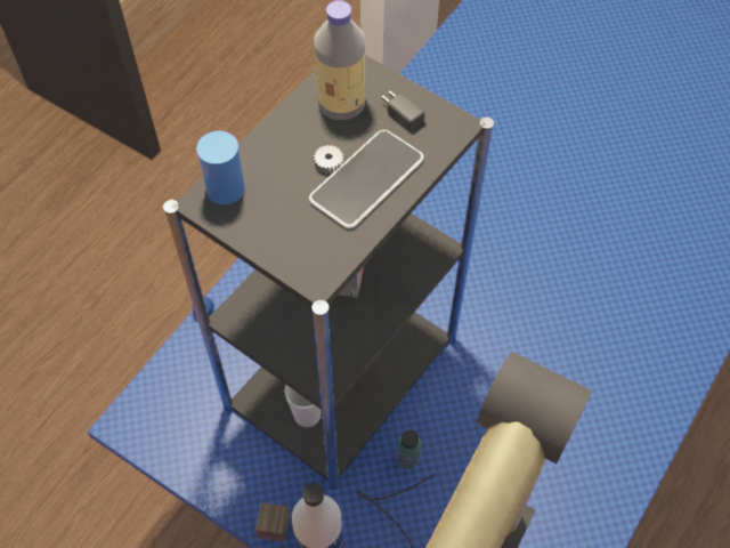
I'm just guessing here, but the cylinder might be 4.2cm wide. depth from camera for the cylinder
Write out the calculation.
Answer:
Actual size ≈ 4.8 cm
Edge pixels: (202, 171), (240, 164)
Apparent size = √((240 - 202)² + (171 - 164)²) = 39 px
Focal length ≈ 970 px
Distance = focal length · actual size / apparent size = 970 · 4.8 / 39 = 119.4 cm
